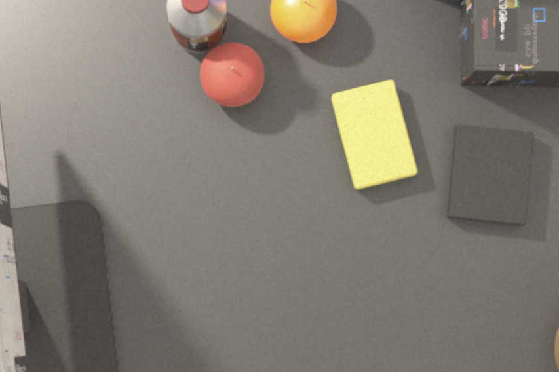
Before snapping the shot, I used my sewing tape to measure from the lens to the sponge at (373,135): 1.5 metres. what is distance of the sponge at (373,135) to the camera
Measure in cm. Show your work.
Distance ≈ 150.0 cm (your figure)
No estimate is needed, so the answer is 150.0 cm.
